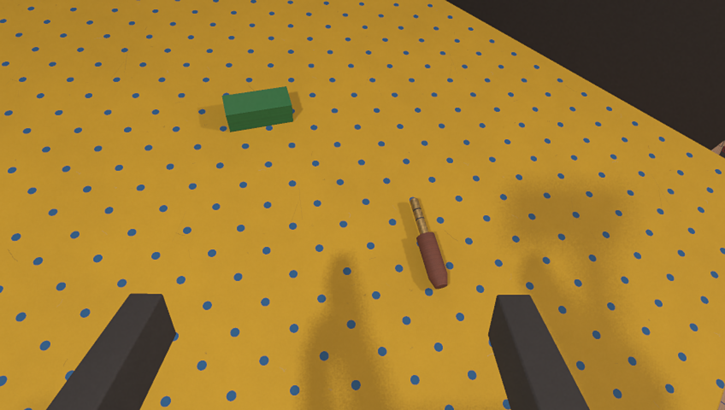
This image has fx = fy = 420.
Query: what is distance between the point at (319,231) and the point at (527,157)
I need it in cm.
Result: About 18 centimeters apart.
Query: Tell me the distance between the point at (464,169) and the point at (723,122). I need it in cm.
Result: About 50.3 centimeters.
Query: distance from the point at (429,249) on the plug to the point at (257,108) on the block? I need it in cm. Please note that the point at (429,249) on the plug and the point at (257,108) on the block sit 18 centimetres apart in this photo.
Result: I get 18 centimeters.
